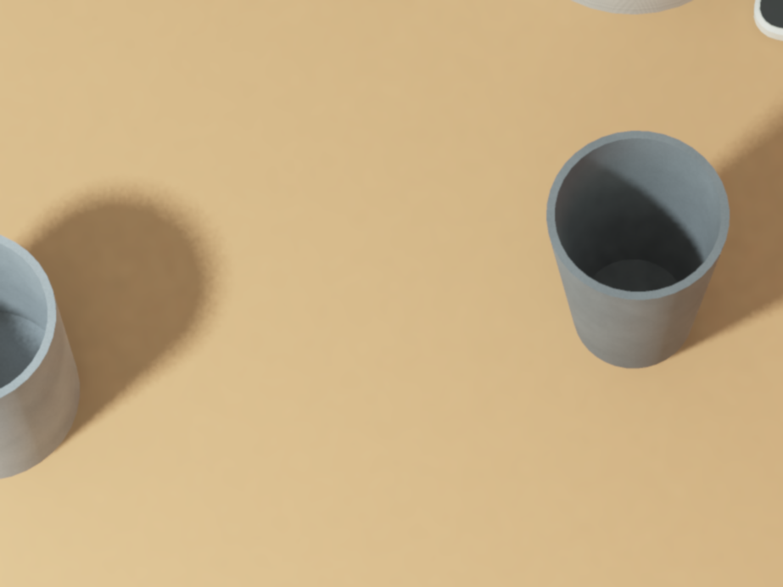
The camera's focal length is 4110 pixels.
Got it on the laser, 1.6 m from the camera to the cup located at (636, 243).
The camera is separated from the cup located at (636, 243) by 1.6 m.
